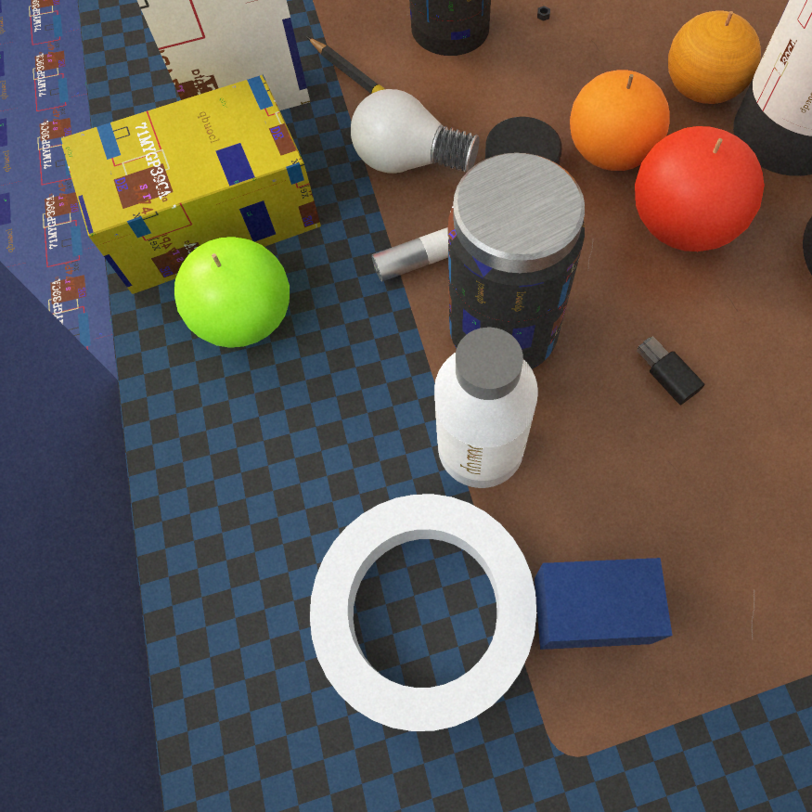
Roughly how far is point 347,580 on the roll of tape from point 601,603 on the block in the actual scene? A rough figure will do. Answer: About 0.13 metres apart.
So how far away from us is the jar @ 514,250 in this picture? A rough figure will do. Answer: Approximately 0.35 metres.
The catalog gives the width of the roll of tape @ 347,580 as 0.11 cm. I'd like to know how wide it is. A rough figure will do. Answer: It looks closer to 0.11 metres, so I'd double-check that 0.11 cm.
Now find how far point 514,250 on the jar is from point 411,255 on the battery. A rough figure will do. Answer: About 0.14 metres, straight-line.
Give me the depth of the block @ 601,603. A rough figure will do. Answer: It's 0.37 metres away.
